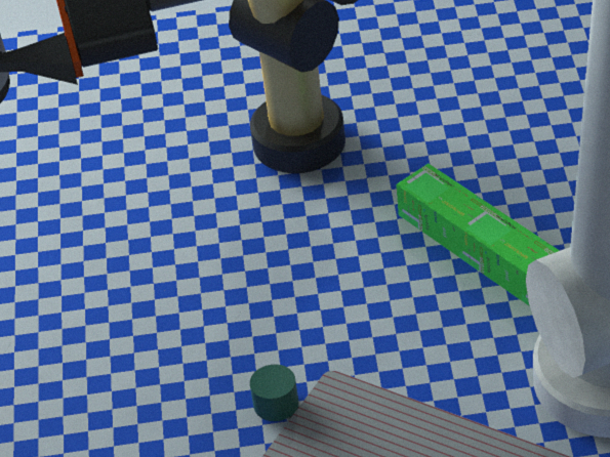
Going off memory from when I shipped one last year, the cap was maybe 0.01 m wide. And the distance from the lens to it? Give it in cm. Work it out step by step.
Actual size ≈ 3.9 cm
Endpoints: (251, 396), (297, 389)
Size in pixels = √((297 - 251)² + (396 - 389)²) = 47 px
Focal length ≈ 1840 px
Distance = focal length × actual size / size in pixels = 1840 × 3.9 / 47 = 152.7 cm
